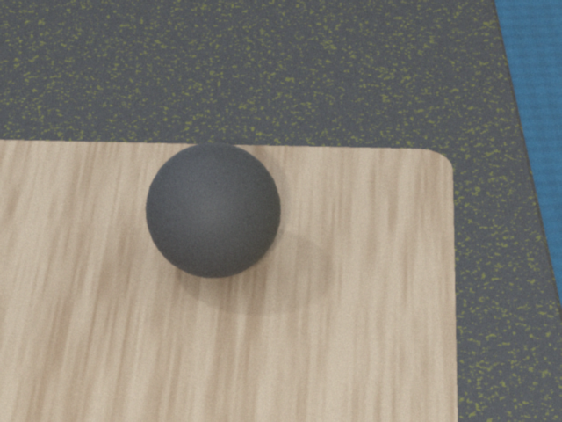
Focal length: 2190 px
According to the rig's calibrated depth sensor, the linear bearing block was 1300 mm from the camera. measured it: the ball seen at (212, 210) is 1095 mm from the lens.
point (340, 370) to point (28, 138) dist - 262 mm
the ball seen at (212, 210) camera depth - 1095 mm
